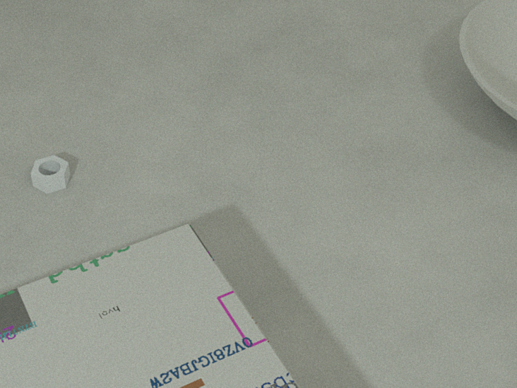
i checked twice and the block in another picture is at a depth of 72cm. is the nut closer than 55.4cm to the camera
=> Yes
